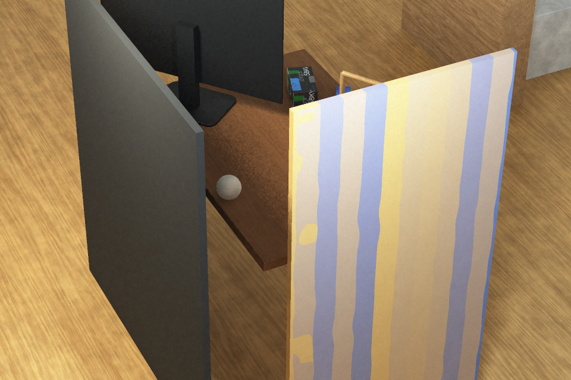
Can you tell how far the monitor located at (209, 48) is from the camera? It's 4.12 m away.
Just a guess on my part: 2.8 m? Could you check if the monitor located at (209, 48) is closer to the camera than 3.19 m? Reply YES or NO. NO.
